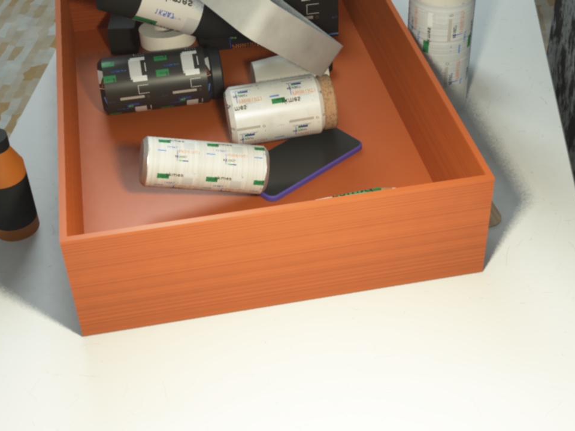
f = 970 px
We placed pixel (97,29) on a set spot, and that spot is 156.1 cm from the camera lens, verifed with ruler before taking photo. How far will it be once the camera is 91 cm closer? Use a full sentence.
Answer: That comes to 65.1 cm.
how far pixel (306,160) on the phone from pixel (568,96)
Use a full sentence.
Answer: In the real scene, pixel (306,160) on the phone and pixel (568,96) are separated by 55.8 cm, point to point.
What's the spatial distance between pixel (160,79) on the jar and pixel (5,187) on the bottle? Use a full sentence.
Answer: Going straight from pixel (160,79) on the jar to pixel (5,187) on the bottle covers 29.2 cm.
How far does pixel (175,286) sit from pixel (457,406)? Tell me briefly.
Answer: Straight-line distance, pixel (457,406) to pixel (175,286): 31.7 cm.
